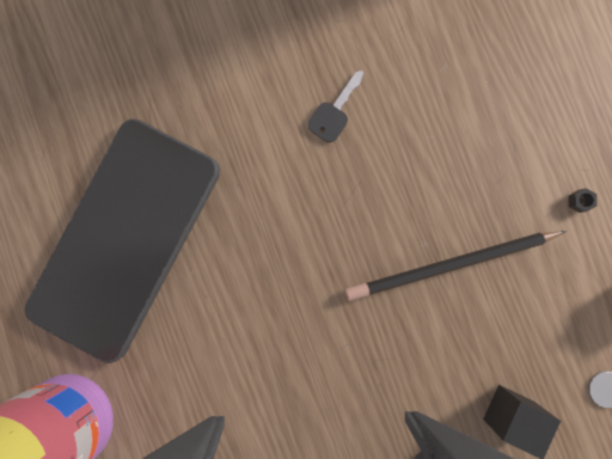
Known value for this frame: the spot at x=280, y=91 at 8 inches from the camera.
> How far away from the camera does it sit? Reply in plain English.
8 inches.
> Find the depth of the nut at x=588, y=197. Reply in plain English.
The camera is 7.6 inches from the nut at x=588, y=197.
